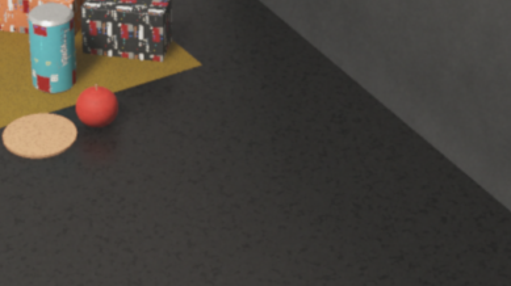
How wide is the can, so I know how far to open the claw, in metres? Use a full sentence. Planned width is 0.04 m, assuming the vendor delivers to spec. In reality, the can is 0.06 m wide.
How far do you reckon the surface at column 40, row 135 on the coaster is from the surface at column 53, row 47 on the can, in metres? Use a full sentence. Going straight from the surface at column 40, row 135 on the coaster to the surface at column 53, row 47 on the can covers 0.14 m.
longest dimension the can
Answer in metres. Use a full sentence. The span of the can along its longest direction is 0.13 m.
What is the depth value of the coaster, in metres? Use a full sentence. The z-distance from the camera to the coaster is 1.58 m.
